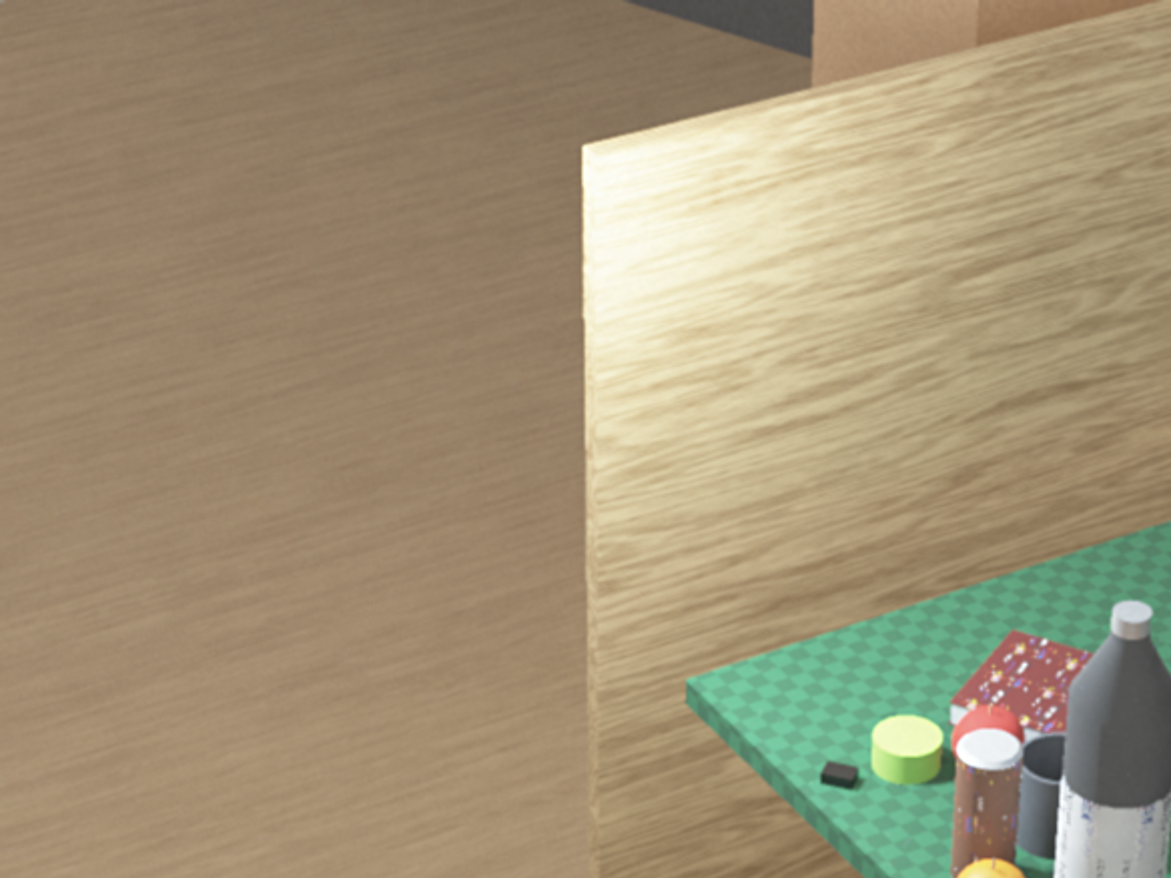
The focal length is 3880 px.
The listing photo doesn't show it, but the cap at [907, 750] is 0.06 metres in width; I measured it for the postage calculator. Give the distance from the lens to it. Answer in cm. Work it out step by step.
Actual size ≈ 6.0 cm (your figure)
Edge pixels: (873, 749), (939, 749)
Size in the image = 939 - 873 = 66 px
Distance = focal length · actual size / size in the image = 3880 · 6.0 / 66 = 352.7 cm
